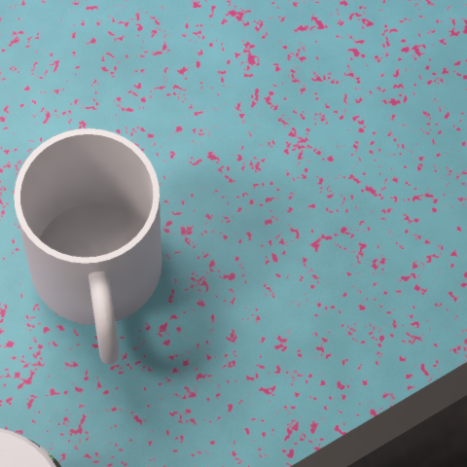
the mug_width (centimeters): 7
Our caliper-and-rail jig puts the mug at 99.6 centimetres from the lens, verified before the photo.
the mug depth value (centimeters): 99.6
